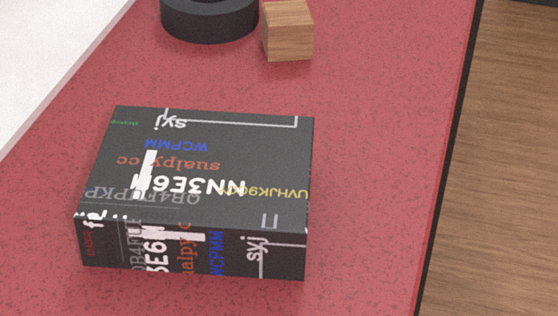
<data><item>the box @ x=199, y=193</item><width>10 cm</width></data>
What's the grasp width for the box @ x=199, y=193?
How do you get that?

Real size ≈ 10.0 cm (as stated)
No estimate is needed, so the answer is 10.0 cm.
